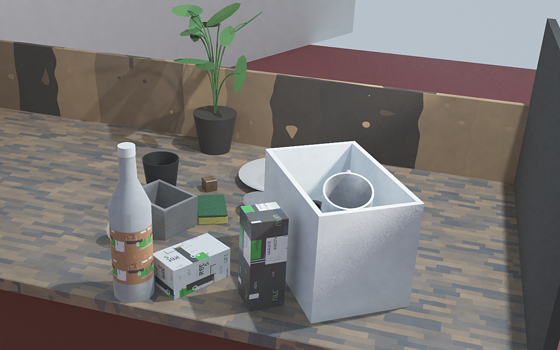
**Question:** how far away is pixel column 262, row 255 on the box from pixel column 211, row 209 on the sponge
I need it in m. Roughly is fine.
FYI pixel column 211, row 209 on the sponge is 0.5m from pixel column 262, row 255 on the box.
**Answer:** 0.5

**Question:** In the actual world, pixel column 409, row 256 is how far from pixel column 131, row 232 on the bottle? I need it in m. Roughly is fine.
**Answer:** 0.7

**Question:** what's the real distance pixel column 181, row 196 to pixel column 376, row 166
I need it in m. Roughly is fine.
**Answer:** 0.6

